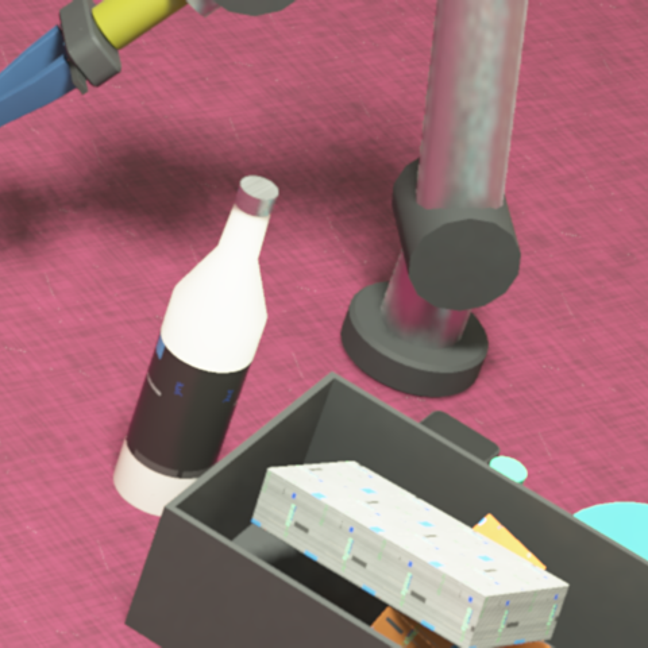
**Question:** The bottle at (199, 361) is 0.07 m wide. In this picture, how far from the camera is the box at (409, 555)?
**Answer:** That's 2.85 m.

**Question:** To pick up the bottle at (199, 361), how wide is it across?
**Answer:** The answer is 0.07 m.

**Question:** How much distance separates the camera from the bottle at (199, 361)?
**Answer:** 2.95 m from the camera.

